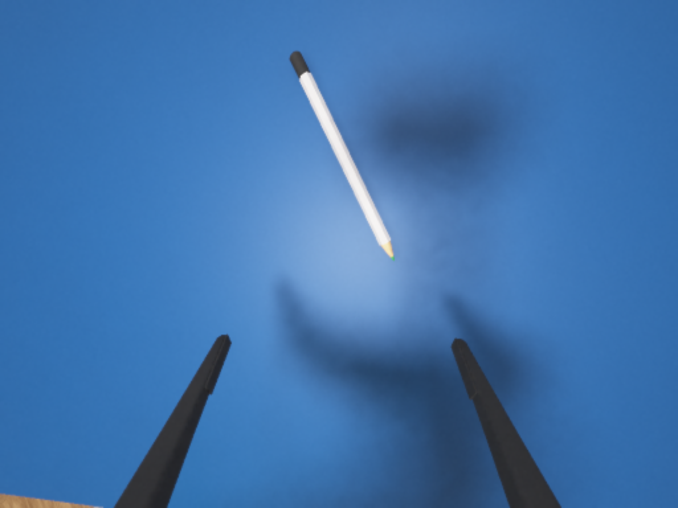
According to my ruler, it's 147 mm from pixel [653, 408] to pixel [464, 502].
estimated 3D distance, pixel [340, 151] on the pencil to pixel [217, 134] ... 93 mm
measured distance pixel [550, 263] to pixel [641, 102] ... 97 mm
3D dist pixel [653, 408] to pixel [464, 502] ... 147 mm
